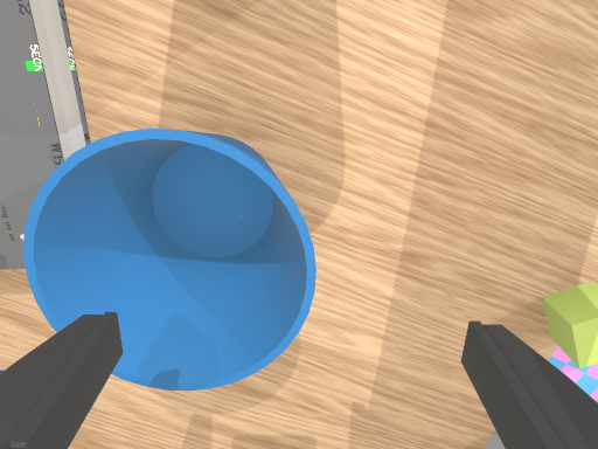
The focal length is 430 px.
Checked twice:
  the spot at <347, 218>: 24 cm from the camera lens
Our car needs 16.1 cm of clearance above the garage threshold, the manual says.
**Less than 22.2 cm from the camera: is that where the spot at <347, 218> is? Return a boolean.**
false

